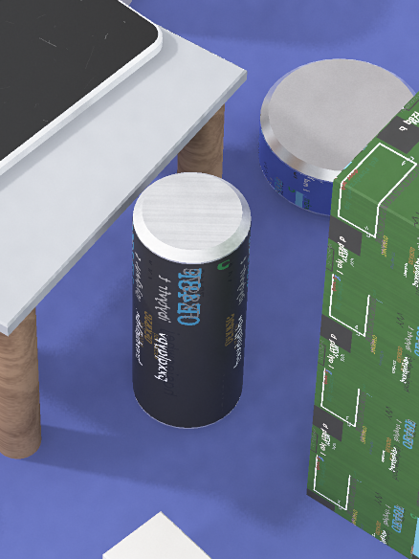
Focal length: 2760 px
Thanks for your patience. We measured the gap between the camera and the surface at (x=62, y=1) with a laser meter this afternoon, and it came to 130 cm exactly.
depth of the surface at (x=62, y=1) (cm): 130
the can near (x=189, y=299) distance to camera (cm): 122
